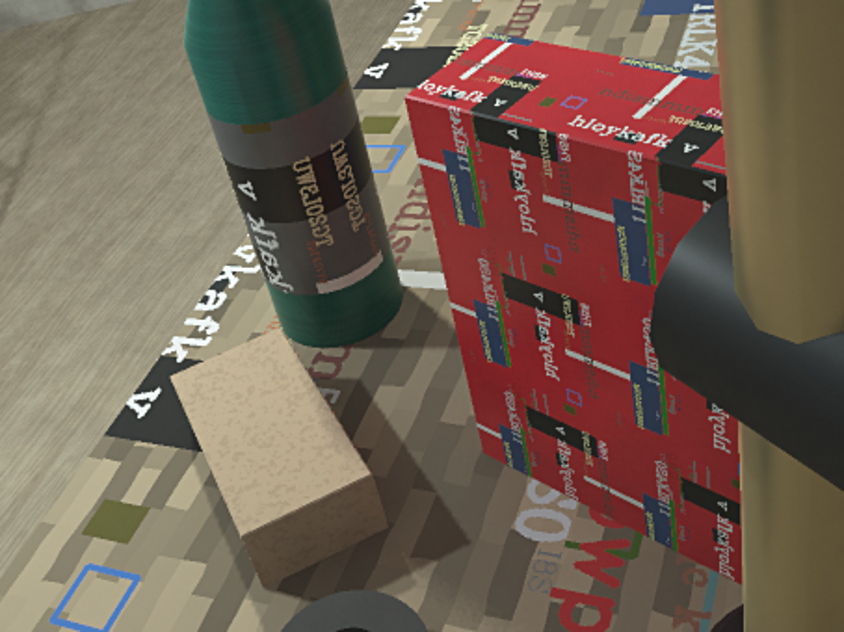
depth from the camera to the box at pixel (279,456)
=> Looks like 51.9 cm.
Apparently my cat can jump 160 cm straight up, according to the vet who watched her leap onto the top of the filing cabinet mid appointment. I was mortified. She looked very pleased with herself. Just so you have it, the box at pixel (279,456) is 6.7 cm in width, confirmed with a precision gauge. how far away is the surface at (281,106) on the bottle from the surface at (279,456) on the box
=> Straight line: 17.5 cm.
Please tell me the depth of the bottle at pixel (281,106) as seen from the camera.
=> 56 cm from the camera.
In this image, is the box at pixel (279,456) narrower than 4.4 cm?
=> No
